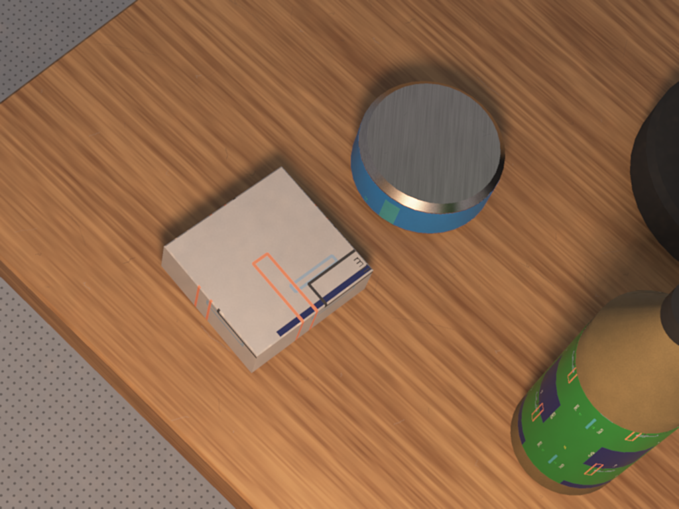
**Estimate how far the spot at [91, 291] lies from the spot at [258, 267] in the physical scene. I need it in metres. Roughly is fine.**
About 0.09 meters.

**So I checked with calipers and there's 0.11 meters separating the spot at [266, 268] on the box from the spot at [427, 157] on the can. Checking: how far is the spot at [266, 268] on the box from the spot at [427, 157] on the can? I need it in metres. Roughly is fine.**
0.11 meters.

